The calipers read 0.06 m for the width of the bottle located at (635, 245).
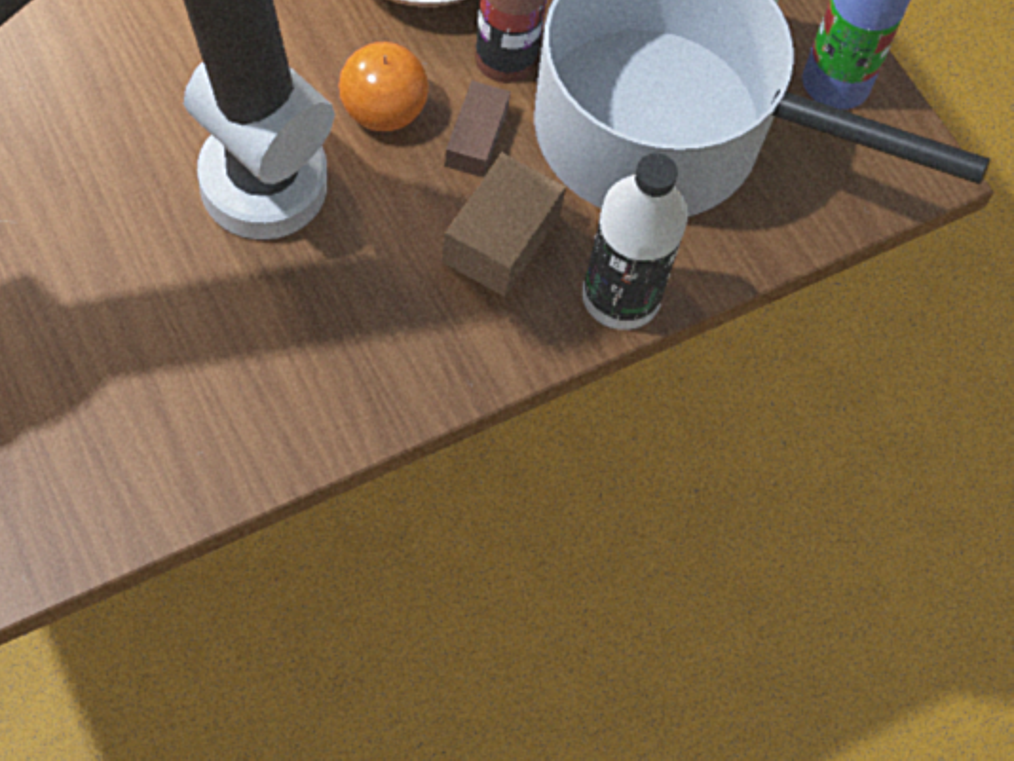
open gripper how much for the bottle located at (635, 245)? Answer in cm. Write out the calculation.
Actual span ≈ 6.0 cm, as given
Answer: 6.0 cm
